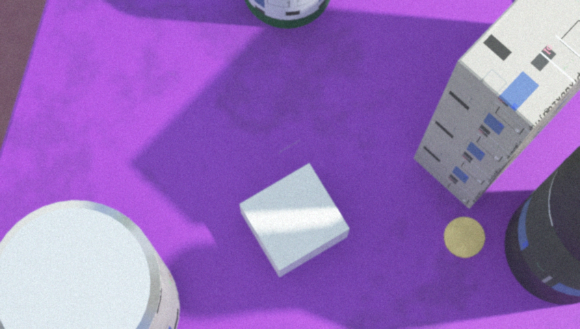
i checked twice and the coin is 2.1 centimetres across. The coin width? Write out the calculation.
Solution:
True size ≈ 2.1 cm (given)
There's nothing to calculate: the width is 2.1 cm.
